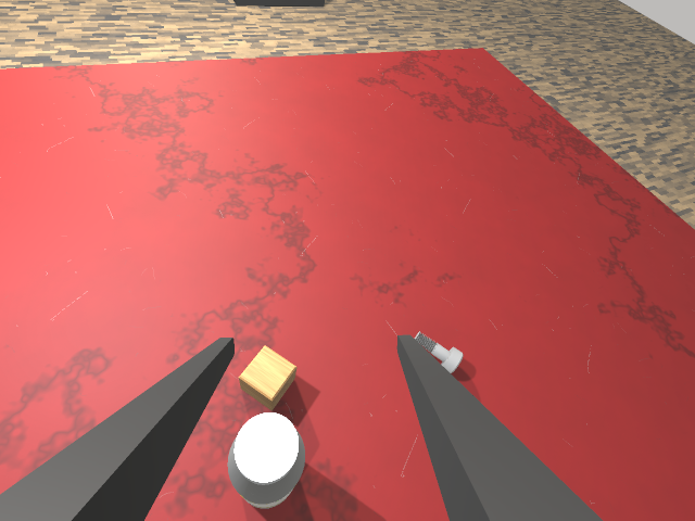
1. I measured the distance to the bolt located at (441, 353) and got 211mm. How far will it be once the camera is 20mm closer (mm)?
191
